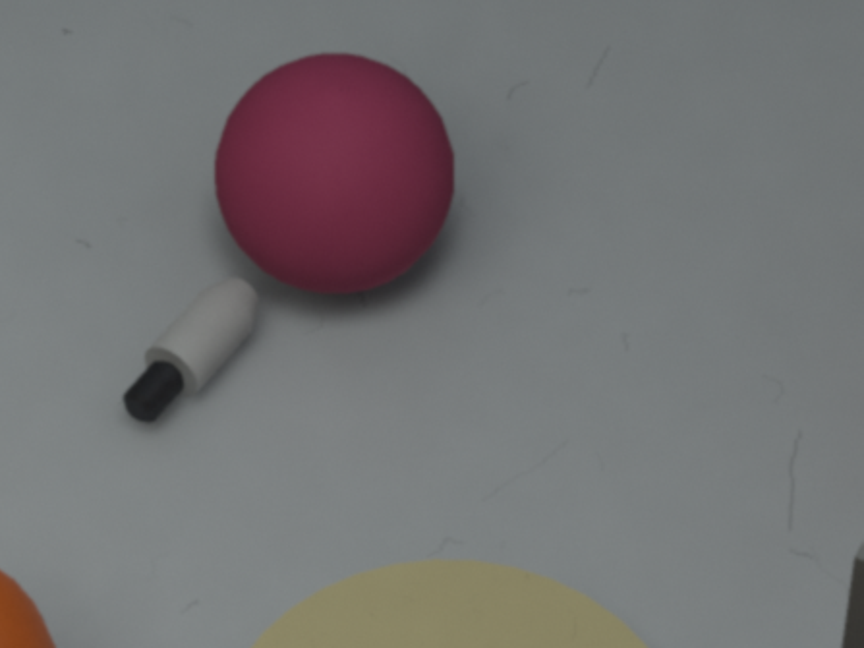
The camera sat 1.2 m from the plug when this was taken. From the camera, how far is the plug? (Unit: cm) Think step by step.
Depth = 120.0 cm, as given
There's nothing to calculate: the depth is 120.0 cm.
